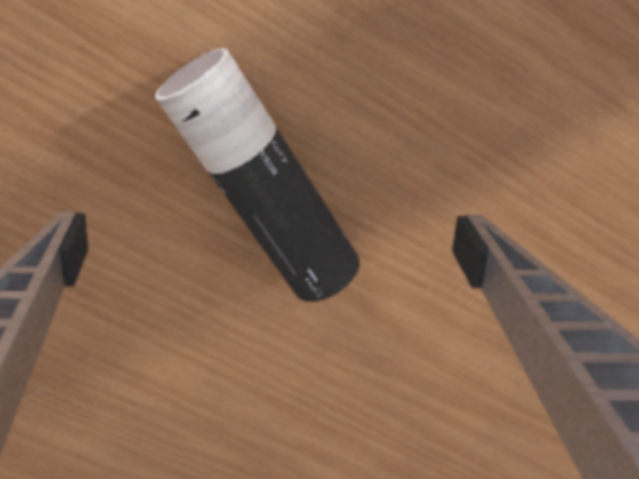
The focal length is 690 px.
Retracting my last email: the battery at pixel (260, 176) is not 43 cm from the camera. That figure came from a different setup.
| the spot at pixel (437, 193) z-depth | 20 cm |
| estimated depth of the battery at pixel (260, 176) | 17 cm |
